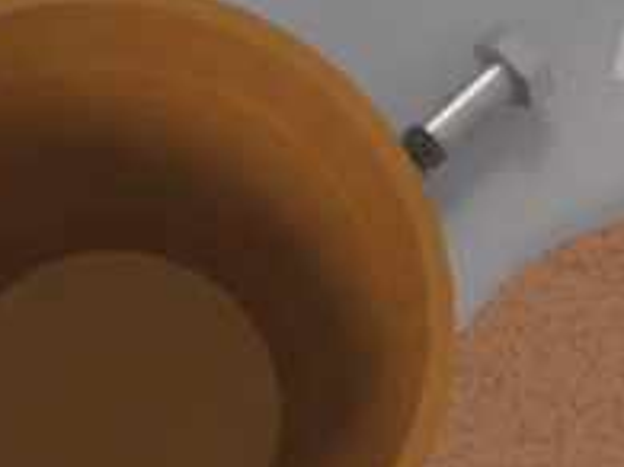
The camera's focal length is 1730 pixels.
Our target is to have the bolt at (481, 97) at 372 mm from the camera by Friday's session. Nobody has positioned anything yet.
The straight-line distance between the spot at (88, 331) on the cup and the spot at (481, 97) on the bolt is 71 mm.
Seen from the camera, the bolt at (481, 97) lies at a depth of 272 mm.
